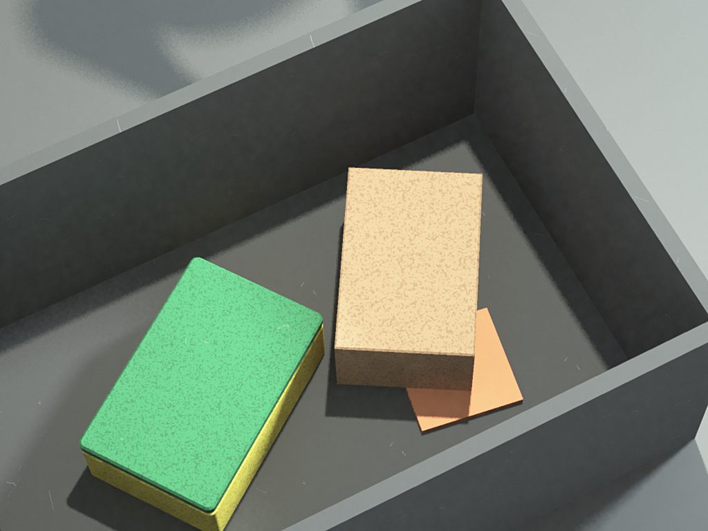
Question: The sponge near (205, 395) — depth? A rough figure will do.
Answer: 0.81 metres

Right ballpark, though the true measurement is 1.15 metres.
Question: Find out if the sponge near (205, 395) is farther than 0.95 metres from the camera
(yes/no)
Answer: yes

